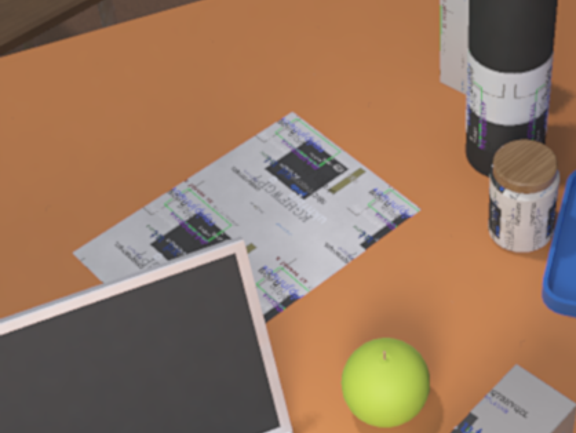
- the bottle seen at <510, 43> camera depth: 1.25 metres
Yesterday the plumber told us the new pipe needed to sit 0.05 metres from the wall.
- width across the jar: 0.07 metres
